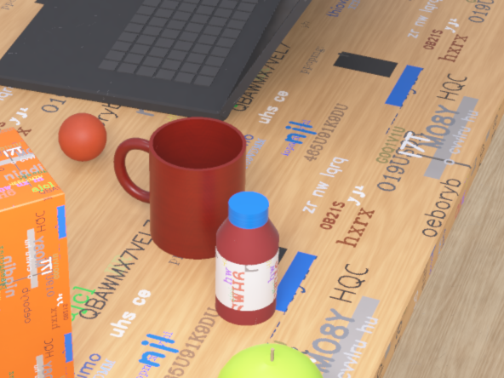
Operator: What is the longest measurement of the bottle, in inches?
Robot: 4.2
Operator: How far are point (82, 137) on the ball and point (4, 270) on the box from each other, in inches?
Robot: 13.1
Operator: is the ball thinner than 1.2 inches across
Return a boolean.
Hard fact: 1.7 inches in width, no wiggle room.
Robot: False
